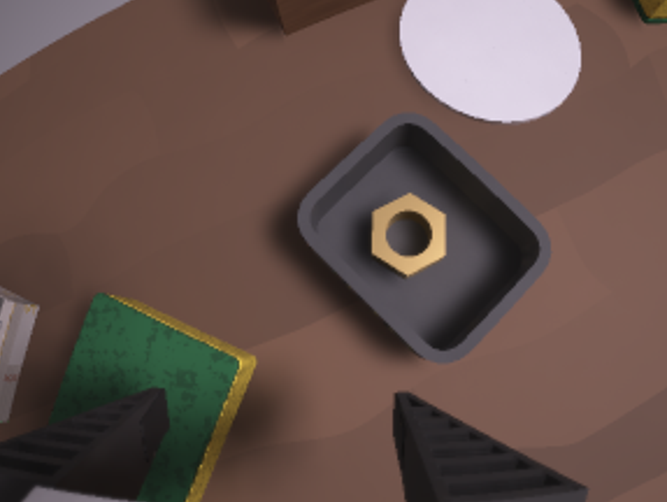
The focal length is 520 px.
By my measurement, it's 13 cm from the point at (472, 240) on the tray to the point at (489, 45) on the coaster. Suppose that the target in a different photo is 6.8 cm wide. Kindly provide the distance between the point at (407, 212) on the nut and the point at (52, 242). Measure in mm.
I get 230 millimetres.
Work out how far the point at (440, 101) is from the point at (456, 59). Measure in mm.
I get 32 millimetres.
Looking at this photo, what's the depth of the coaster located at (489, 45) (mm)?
The camera is 309 millimetres from the coaster located at (489, 45).
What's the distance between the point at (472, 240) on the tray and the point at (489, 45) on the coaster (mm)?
Straight line: 130 millimetres.
